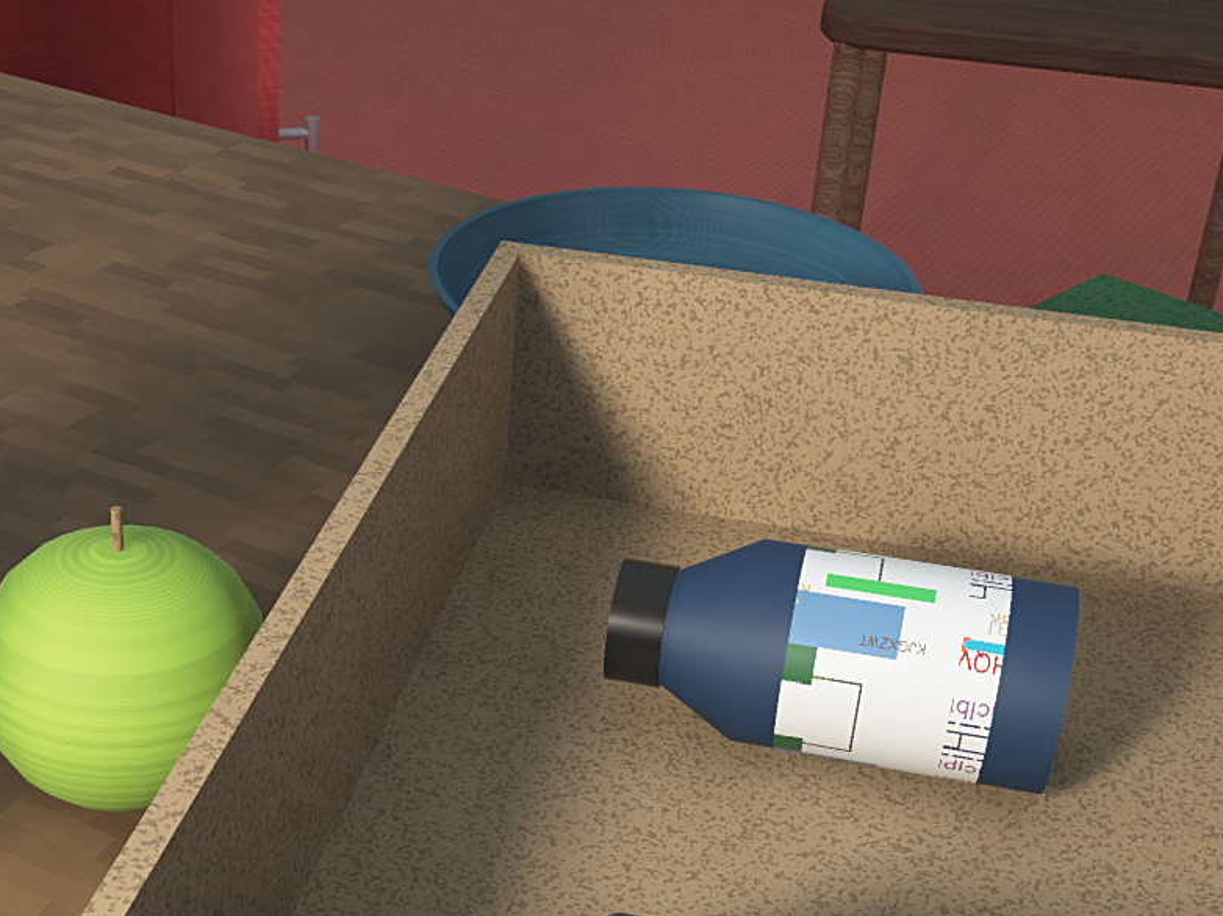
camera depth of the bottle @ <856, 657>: 495 millimetres
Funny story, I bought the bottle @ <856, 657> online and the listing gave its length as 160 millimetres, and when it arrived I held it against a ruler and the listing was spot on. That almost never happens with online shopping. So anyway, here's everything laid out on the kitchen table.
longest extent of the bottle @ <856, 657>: 160 millimetres
